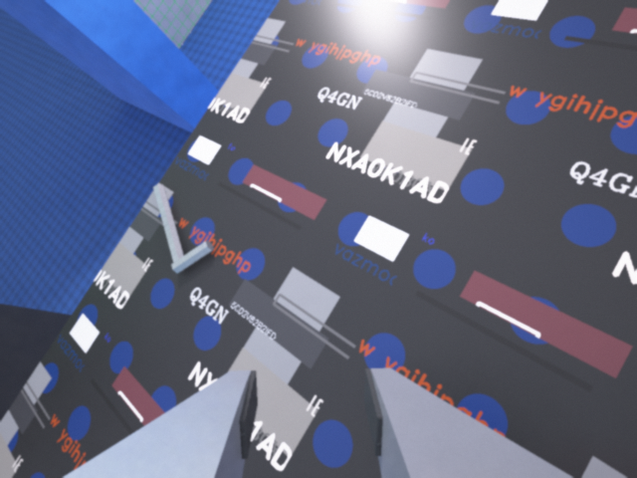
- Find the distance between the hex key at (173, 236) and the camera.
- 26.3cm
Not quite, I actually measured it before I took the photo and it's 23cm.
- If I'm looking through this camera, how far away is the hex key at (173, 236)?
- 23cm
